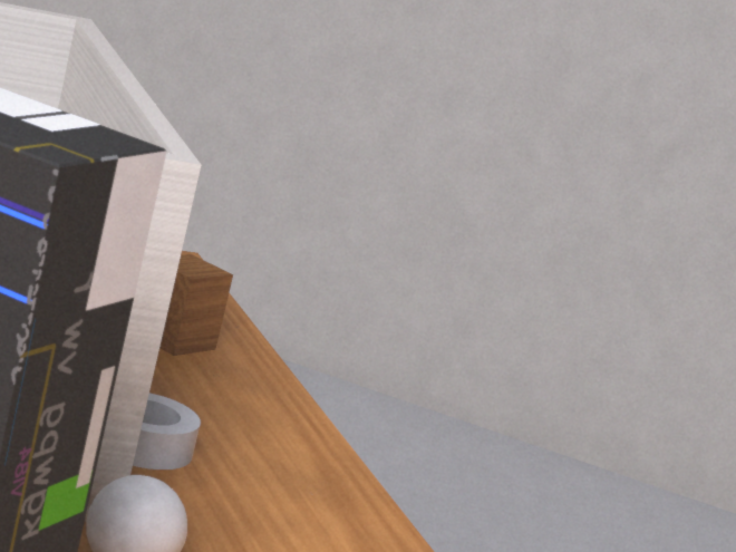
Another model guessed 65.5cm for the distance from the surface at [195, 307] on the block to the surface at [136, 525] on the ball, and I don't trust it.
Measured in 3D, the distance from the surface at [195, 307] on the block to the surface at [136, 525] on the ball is 31cm.
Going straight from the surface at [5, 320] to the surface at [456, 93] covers 309.1cm.
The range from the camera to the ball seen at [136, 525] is 75.7cm.
